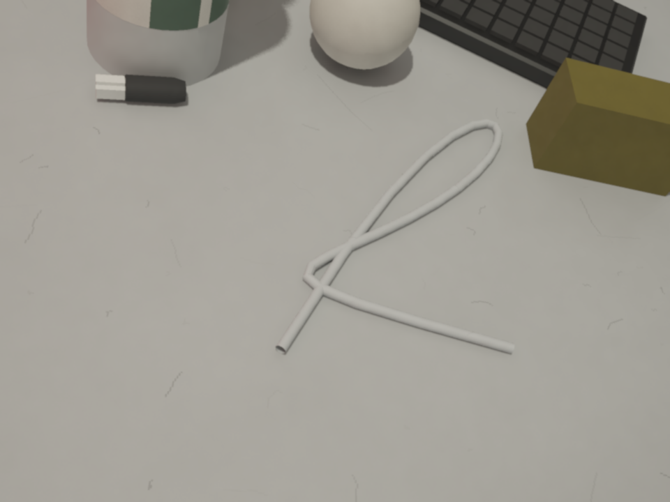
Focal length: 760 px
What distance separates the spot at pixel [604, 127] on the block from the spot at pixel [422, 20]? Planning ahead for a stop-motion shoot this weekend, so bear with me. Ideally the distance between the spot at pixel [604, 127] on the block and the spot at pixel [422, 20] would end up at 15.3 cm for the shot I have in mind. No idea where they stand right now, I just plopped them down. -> 15.2 cm.
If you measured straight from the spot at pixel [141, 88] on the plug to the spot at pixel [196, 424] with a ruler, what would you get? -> 18.9 cm.
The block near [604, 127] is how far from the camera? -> 43.5 cm.
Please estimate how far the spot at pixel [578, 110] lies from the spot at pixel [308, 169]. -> 15.5 cm.
